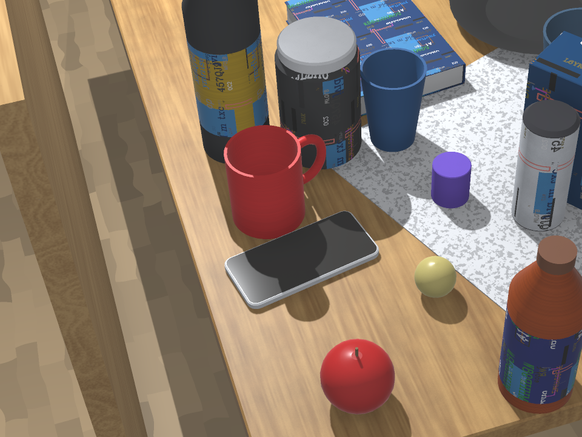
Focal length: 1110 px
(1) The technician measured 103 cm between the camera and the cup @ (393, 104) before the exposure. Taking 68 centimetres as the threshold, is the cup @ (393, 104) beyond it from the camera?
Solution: Yes
